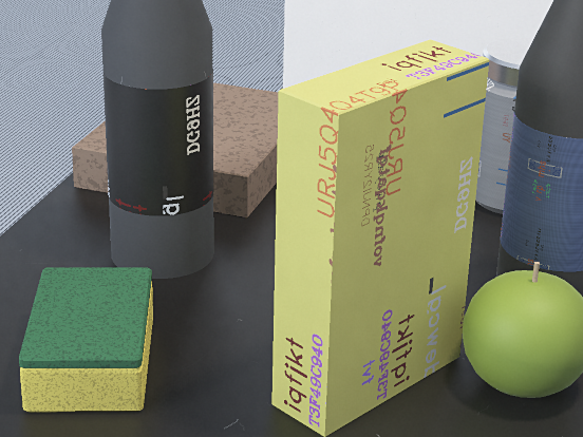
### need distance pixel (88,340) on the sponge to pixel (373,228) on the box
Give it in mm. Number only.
150

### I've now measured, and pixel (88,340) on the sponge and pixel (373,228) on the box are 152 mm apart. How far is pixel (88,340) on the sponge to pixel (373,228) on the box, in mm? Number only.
152

